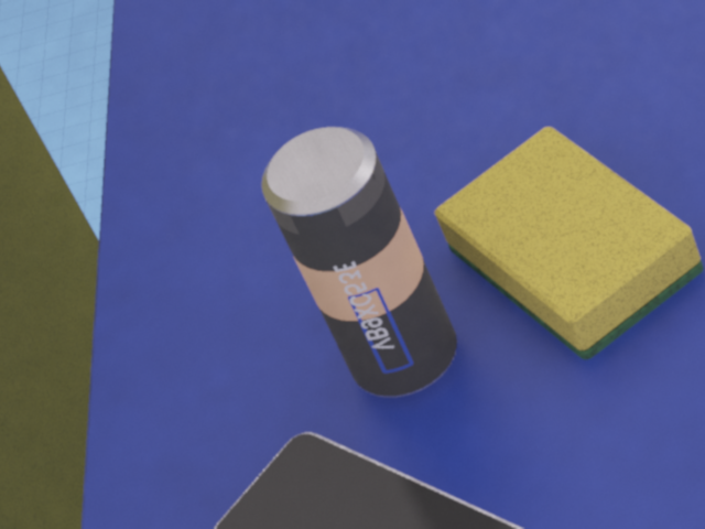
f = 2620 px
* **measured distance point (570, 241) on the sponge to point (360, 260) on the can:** 11.5 cm
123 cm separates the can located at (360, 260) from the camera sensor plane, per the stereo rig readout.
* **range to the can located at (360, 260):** 123 cm
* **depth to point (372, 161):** 121.6 cm
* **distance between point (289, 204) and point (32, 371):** 87.5 cm
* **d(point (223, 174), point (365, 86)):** 9.5 cm
